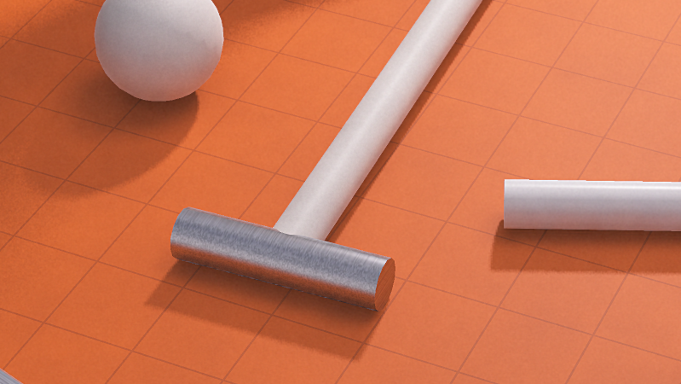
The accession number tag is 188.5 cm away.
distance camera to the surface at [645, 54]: 116.9 cm
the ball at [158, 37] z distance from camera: 110 cm
